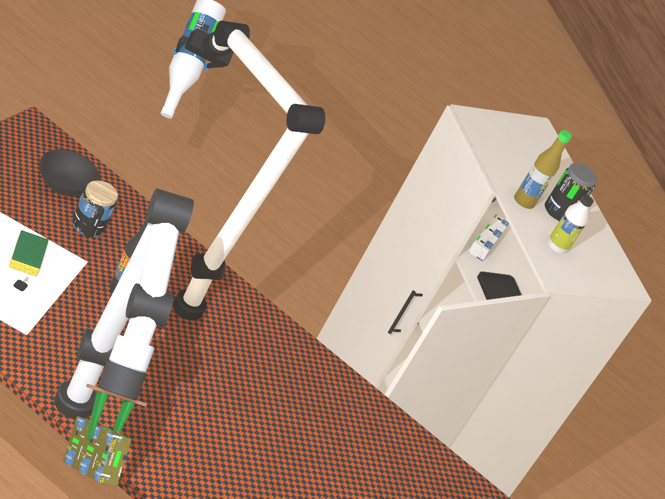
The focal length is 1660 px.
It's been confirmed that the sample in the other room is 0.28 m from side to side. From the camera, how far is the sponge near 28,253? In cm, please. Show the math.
Real span ≈ 6.4 cm
Endpoints: (15, 248), (42, 257)
Span in the image = √((42 − 15)² + (257 − 248)²) = 28 px
Distance from the camera = focal length × real span ÷ span in the image = 1660 × 6.4 ÷ 28 = 379.4 cm
